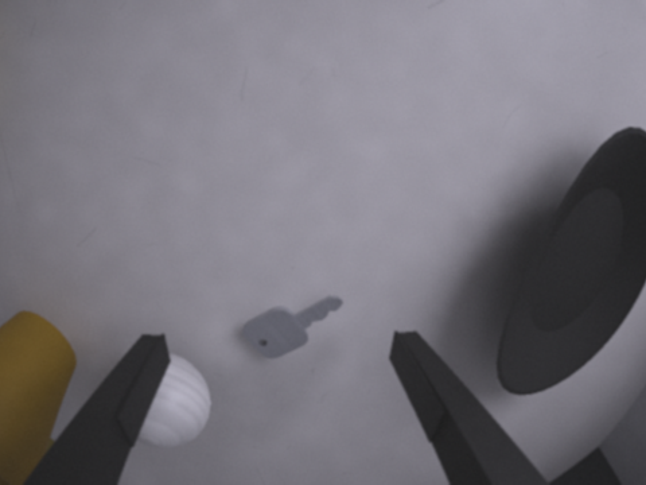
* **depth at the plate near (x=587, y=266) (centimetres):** 13.8
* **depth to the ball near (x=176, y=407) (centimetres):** 9.2
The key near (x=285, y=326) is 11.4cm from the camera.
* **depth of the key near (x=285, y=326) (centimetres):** 11.4
